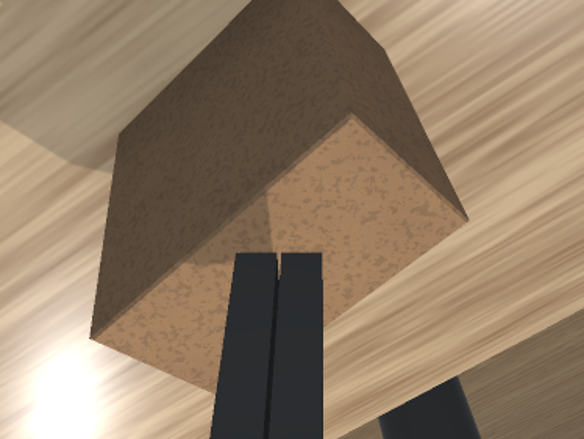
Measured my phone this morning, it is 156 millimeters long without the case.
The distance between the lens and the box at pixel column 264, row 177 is 152 millimeters.
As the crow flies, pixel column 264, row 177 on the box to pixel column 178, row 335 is 53 millimeters.
